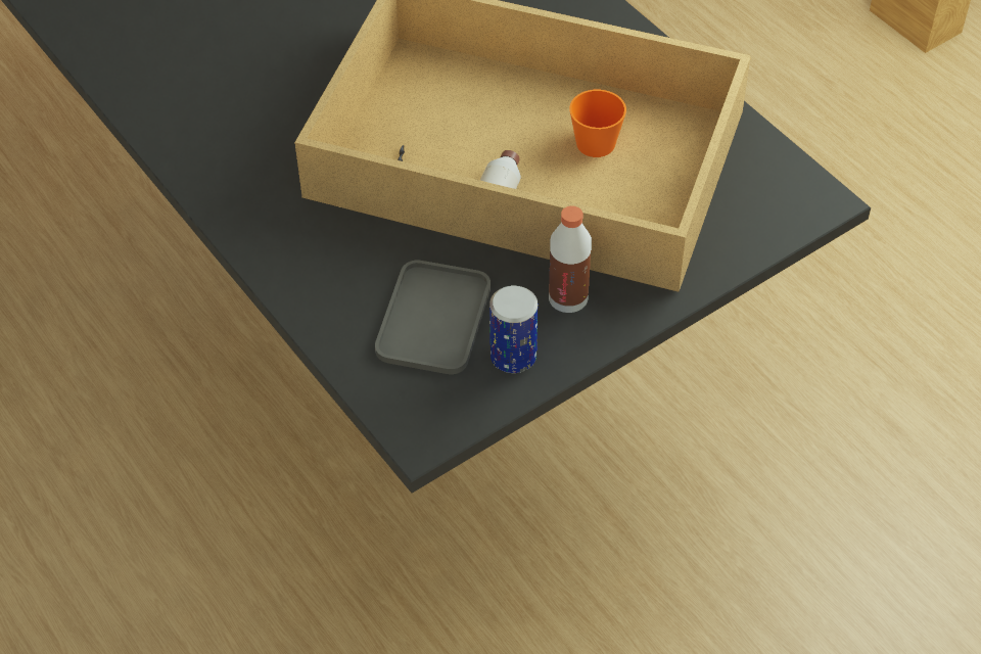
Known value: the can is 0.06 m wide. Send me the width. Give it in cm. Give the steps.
True span = 6.0 cm, as given
No estimate is needed, so the answer is 6.0 cm.
